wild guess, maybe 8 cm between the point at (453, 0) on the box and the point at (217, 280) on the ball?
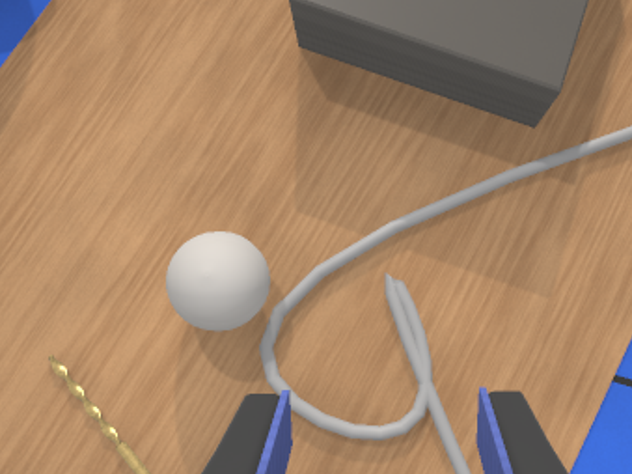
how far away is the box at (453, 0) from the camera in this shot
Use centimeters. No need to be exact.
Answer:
17 cm.
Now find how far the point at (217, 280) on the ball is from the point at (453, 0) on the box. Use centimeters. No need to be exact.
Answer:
10 cm.
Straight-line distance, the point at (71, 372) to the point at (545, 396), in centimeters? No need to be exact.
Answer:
14 cm.
